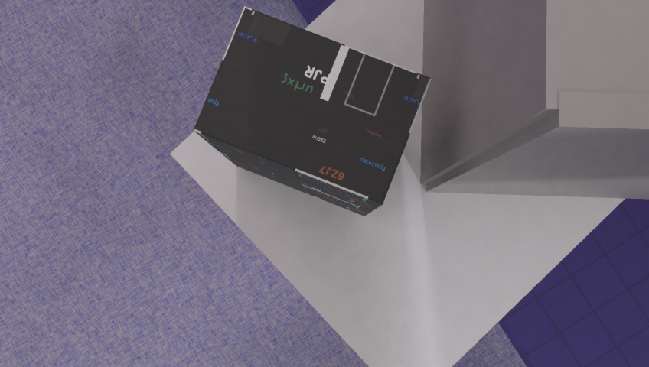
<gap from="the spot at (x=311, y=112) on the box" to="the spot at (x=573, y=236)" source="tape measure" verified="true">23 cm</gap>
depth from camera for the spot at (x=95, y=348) Around 118.8 cm.
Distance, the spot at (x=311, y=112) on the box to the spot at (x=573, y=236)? 23 cm.
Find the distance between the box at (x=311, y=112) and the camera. Around 31.1 cm.
